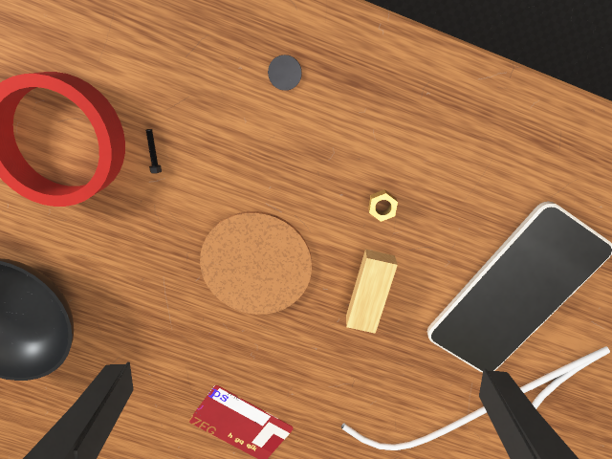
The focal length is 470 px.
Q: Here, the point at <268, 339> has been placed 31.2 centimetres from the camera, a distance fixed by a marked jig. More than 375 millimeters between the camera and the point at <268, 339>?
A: No
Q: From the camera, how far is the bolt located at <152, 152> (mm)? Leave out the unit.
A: 264
